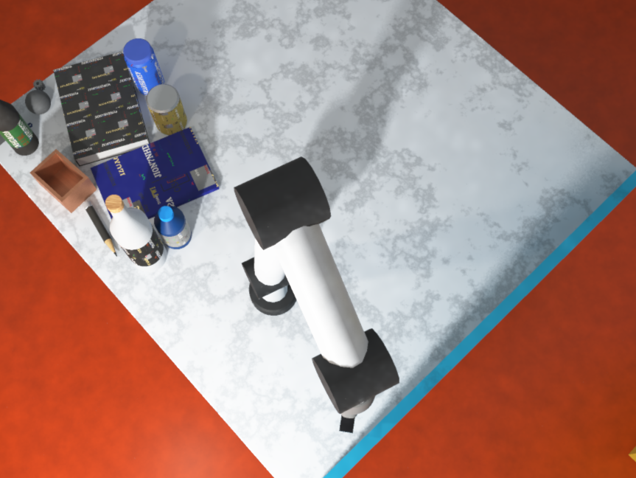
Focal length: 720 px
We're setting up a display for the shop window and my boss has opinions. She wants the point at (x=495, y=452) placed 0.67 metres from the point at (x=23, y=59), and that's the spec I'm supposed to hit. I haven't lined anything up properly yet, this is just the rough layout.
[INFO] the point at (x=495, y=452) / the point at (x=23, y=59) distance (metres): 2.07
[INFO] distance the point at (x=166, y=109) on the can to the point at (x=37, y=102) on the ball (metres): 0.32
